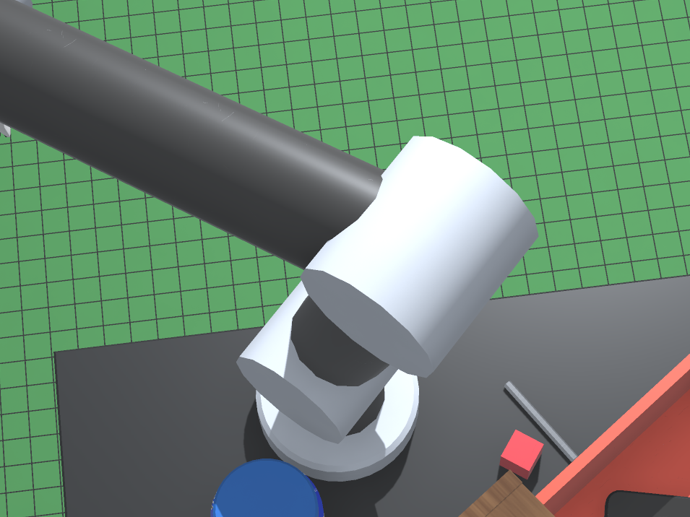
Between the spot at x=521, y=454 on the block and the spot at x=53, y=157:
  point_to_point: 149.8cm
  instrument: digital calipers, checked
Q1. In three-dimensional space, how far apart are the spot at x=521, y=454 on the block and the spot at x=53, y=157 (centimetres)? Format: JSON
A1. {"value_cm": 149.8}

